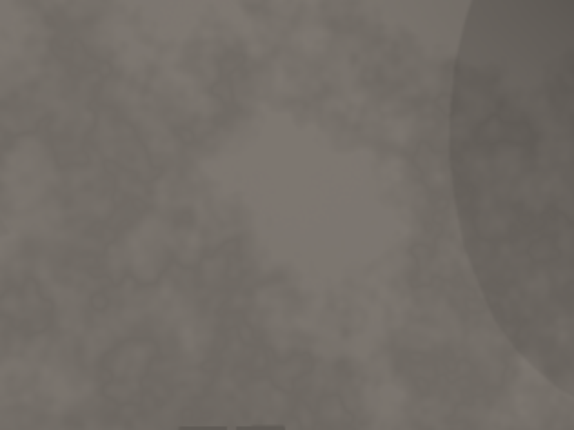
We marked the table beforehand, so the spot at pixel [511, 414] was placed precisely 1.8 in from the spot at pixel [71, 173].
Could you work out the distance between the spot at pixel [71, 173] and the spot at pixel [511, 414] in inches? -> 1.8
